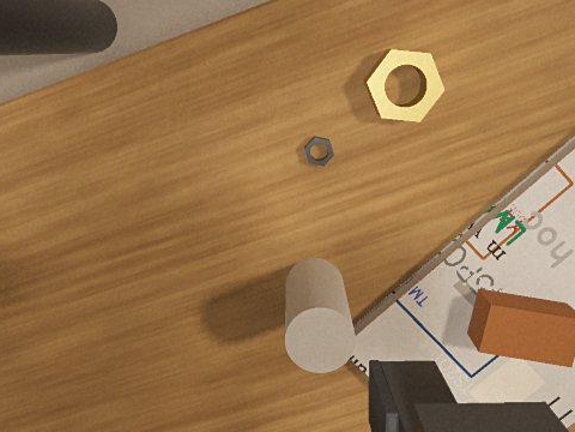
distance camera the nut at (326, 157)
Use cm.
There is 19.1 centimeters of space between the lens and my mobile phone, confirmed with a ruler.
40.7 centimeters.
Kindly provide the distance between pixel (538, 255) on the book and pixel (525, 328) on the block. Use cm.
My estimate is 4.7 centimeters.
